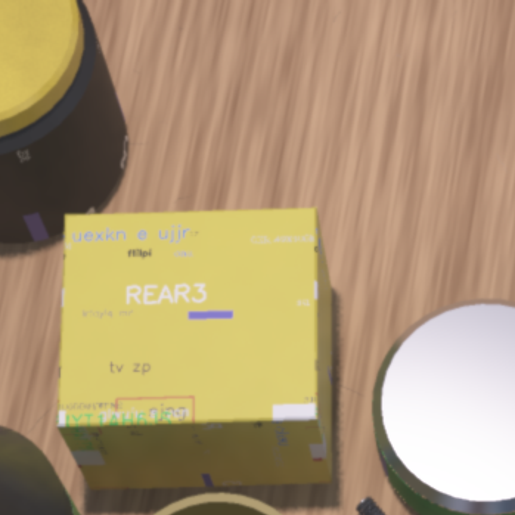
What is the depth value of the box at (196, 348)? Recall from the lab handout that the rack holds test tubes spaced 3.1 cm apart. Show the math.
Actual span ≈ 10.0 cm
Edge pixels: (59, 352), (329, 345)
Span in pixels = sqrt((329 - 59)^2 + (352 - 345)^2) = 270 px
Focal length ≈ 2390 px
Distance = focal length * actual span / span in pixels = 2390 * 10.0 / 270 = 88.5 cm
